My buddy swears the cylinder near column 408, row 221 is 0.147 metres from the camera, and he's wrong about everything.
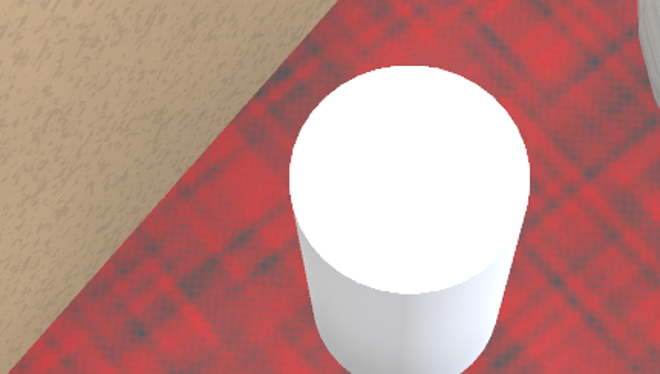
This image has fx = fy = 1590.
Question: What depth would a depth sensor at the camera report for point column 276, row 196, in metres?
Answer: 0.273 metres.

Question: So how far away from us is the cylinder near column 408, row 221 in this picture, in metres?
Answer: 0.204 metres.

